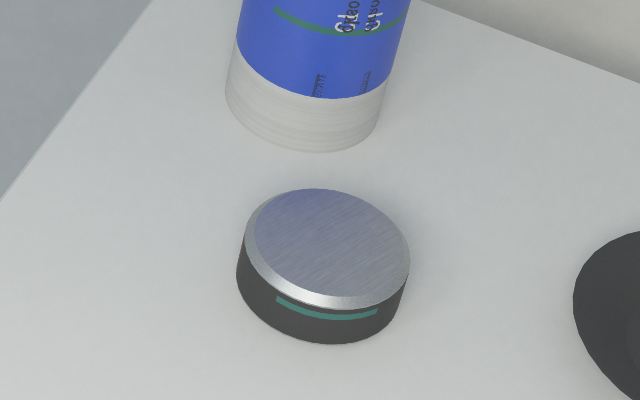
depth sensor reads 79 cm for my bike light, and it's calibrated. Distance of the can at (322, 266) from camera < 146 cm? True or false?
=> true
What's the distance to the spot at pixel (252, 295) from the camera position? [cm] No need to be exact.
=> 106 cm
